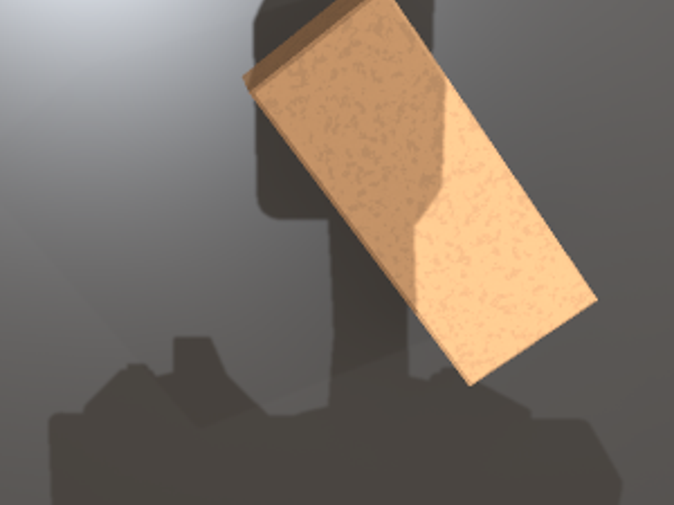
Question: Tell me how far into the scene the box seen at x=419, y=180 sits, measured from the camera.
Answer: About 7.8 in

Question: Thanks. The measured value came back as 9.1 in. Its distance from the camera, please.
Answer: 9.1 in

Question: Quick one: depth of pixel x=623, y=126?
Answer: About 10.7 in

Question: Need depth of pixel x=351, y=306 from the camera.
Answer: About 10.9 in

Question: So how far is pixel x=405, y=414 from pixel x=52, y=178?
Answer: About 4.7 in

